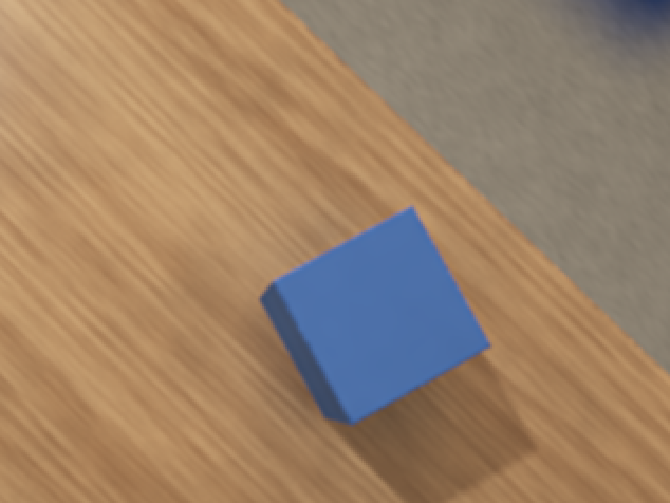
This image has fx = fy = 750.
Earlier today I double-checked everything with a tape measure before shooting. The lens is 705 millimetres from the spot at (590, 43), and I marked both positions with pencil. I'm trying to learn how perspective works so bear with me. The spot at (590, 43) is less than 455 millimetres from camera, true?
nope

